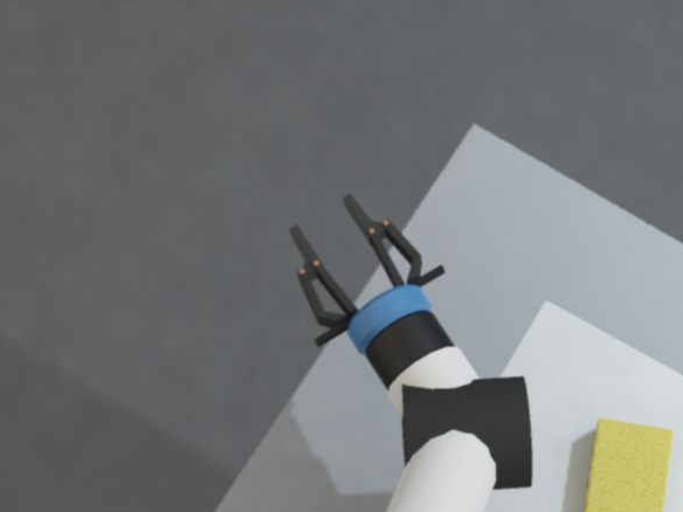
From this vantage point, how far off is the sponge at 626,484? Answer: About 2.44 m from the camera.
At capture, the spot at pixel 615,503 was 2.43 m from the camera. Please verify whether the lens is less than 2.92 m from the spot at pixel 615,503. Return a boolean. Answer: True
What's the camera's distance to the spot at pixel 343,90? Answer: 3.33 m.
